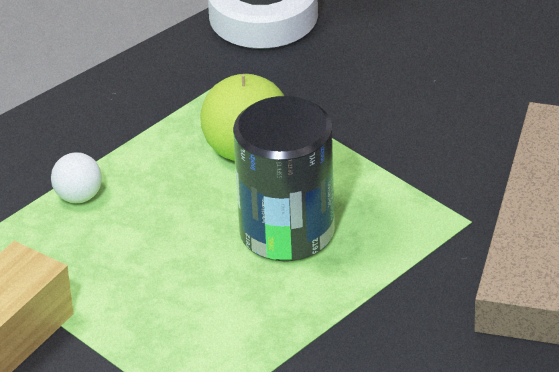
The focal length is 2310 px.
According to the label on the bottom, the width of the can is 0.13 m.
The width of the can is 0.13 m.
